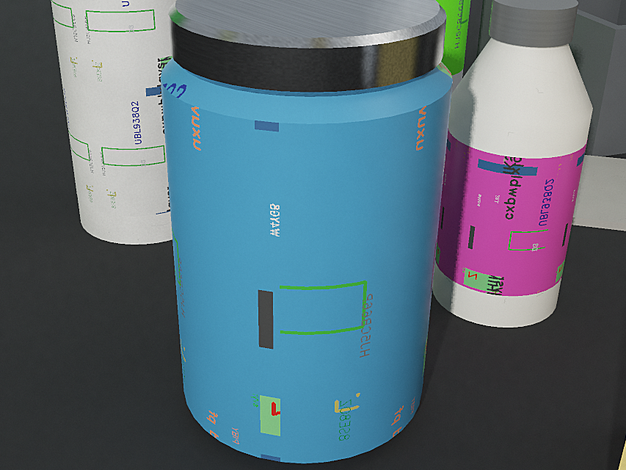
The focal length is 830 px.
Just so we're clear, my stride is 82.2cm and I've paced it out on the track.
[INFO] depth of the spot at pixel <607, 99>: 47.4cm
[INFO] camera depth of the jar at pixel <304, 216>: 21.8cm
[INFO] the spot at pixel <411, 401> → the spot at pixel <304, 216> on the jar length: 8.8cm
